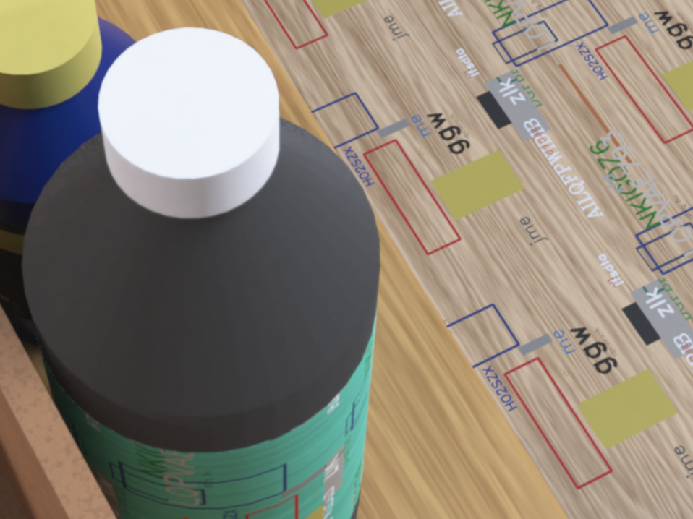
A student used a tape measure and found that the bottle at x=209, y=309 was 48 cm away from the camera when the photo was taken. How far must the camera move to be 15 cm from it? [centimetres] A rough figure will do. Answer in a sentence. That would be 33 cm.
